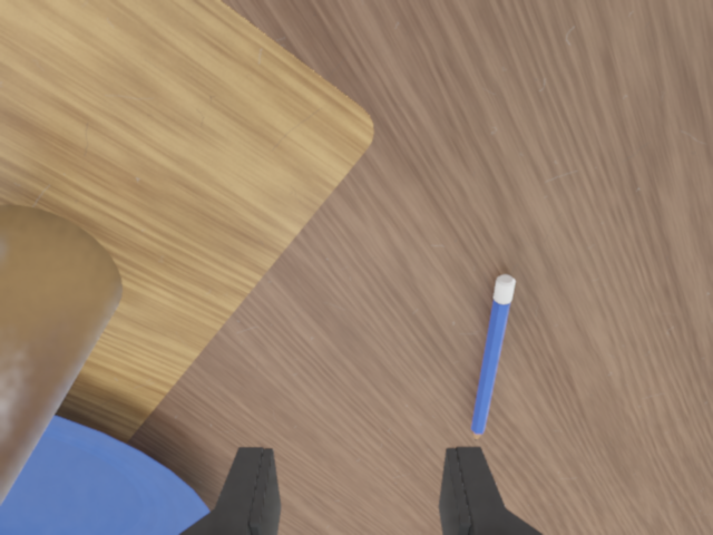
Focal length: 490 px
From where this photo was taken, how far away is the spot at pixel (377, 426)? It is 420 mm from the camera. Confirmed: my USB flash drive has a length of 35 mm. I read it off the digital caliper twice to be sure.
420 mm
